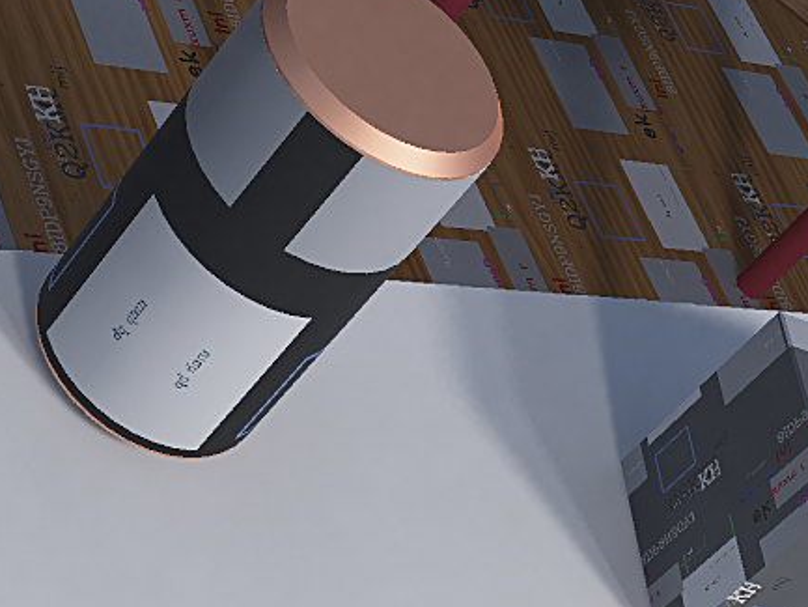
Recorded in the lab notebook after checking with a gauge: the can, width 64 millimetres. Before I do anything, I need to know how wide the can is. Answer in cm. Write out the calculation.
Real span ≈ 6.4 cm (as stated)
So the width is 6.4 cm.
